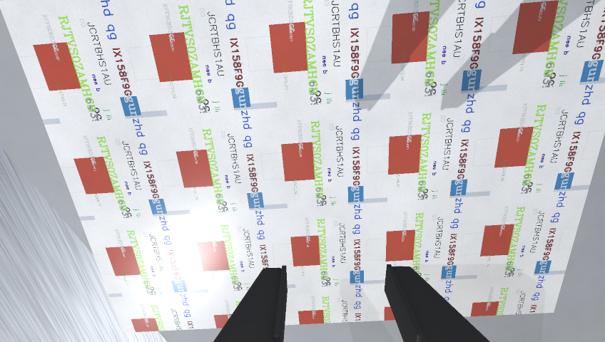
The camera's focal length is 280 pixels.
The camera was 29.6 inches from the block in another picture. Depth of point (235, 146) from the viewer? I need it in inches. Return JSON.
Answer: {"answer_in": 5.9}
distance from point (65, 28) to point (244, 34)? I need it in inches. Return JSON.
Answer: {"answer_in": 3.4}
